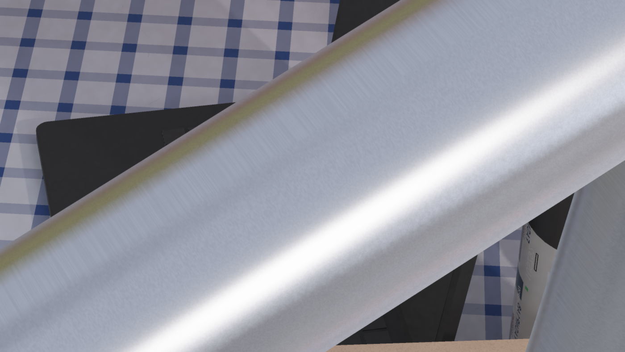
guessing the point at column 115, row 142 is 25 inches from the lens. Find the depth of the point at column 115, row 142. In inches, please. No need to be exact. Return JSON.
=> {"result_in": 61}
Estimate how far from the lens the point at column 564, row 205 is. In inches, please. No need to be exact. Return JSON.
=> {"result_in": 49}
